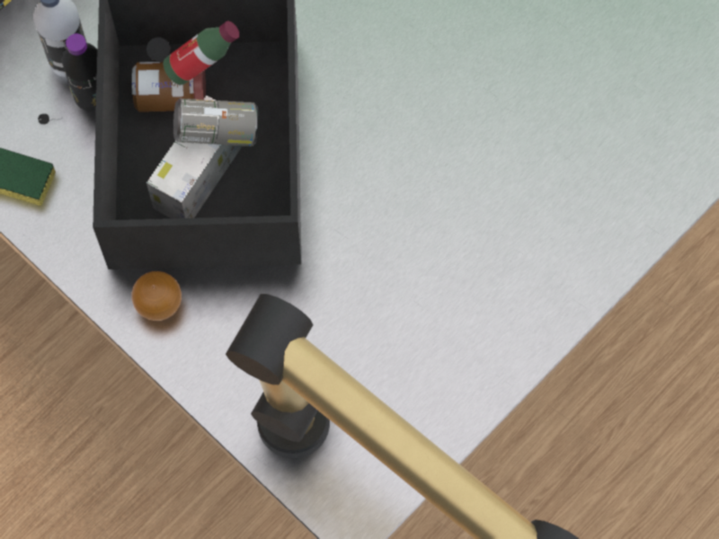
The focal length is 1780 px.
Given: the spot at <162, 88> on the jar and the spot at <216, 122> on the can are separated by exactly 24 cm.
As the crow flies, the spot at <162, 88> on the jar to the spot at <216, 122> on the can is 24 cm.
